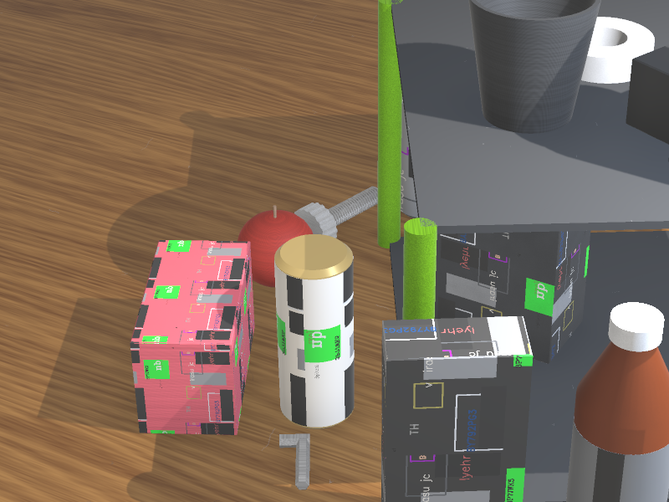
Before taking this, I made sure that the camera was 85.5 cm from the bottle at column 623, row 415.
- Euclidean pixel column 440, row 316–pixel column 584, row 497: 27.7 cm.
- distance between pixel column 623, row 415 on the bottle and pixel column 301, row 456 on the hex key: 25.7 cm.
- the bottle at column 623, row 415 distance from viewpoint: 85.5 cm.
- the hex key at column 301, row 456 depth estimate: 102.6 cm.
